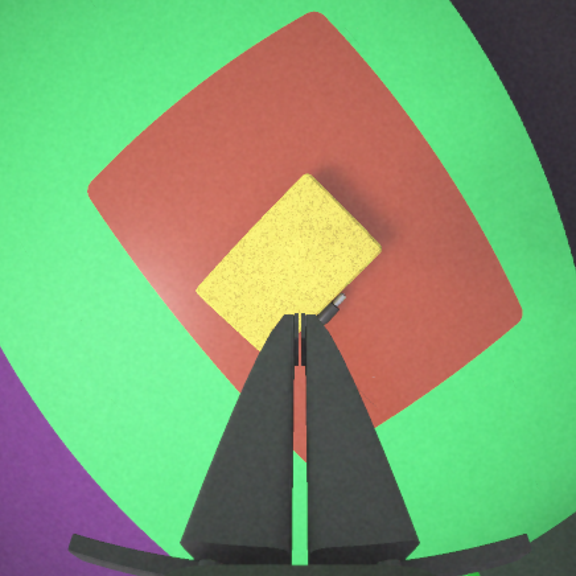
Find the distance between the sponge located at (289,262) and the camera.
9.5 inches
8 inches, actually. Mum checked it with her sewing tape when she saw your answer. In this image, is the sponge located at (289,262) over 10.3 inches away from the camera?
no
